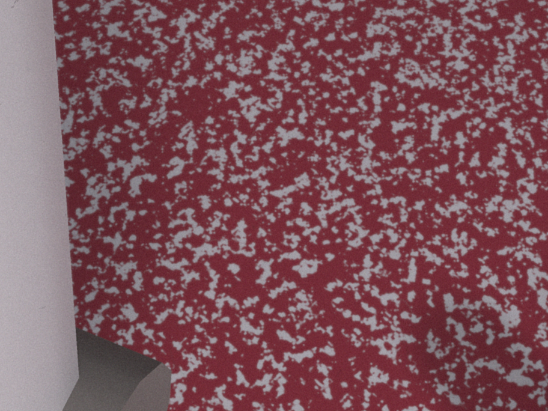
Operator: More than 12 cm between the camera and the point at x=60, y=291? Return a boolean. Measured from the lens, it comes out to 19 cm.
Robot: true
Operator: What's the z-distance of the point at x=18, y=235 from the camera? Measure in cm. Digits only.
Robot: 16
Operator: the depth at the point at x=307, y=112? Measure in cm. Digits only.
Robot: 51
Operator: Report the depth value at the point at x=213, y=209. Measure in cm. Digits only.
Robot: 48
